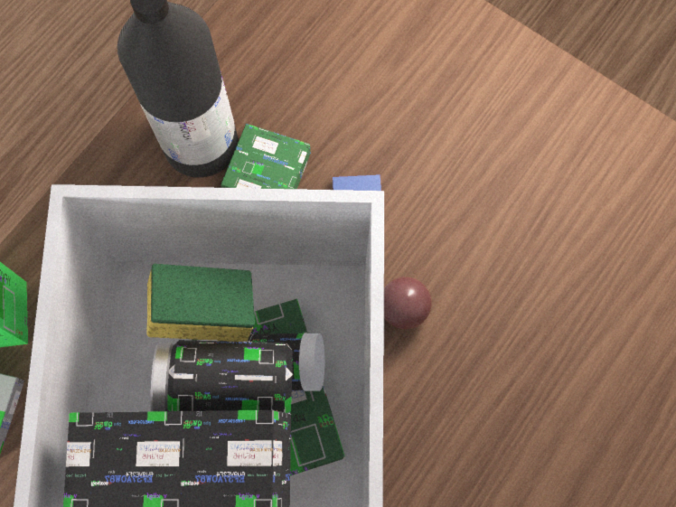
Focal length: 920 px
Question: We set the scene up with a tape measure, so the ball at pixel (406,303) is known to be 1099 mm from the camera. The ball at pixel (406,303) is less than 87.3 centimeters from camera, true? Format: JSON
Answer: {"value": false}

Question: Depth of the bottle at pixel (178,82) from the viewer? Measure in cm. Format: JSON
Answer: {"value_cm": 95.8}

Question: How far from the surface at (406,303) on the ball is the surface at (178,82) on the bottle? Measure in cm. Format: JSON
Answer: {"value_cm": 37.1}

